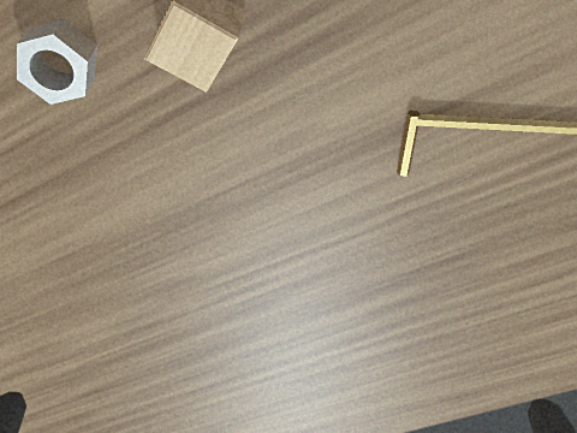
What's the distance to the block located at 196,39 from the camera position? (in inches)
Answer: about 8.7 in
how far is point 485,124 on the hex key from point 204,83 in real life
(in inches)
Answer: about 4.3 in
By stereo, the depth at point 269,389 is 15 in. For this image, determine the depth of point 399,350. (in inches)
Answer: about 13.9 in
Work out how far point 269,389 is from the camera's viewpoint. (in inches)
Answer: 15 in
